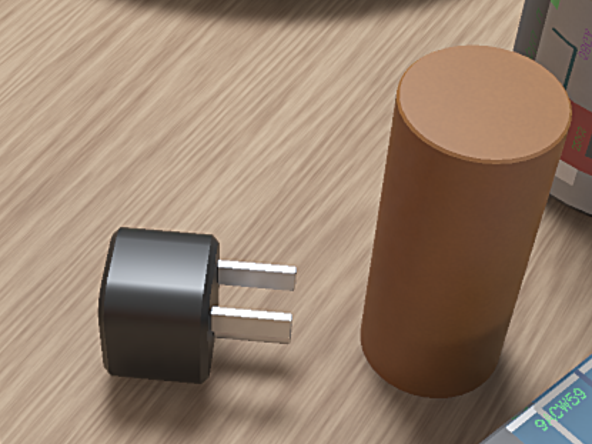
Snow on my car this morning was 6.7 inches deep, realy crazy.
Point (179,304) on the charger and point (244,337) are 1 inch apart.
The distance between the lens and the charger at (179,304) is 9.8 inches.
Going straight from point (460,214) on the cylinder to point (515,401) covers 2.5 inches.
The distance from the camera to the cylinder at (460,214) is 8.9 inches.
